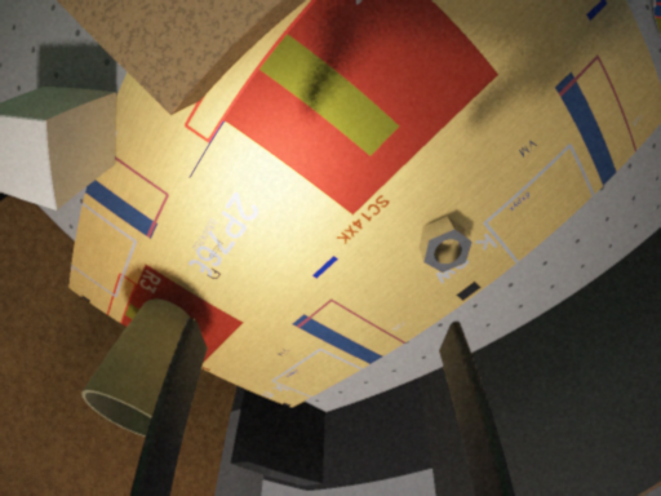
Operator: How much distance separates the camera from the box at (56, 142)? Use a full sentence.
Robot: Seen from the camera, the box at (56, 142) lies at a depth of 4.5 inches.
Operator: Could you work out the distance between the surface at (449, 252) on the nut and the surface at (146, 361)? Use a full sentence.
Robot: Measured point to point, the surface at (449, 252) on the nut and the surface at (146, 361) are 9.7 inches apart.
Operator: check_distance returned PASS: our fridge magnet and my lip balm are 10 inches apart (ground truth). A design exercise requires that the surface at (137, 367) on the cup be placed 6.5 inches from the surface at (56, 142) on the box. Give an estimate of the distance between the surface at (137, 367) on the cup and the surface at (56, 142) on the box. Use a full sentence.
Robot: Going straight from the surface at (137, 367) on the cup to the surface at (56, 142) on the box covers 6.6 inches.
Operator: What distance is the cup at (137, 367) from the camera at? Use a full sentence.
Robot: Along the camera's viewing axis, the cup at (137, 367) is 7.7 inches out.
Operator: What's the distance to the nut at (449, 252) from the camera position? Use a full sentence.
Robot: The distance between the lens and the nut at (449, 252) is 8.6 inches.
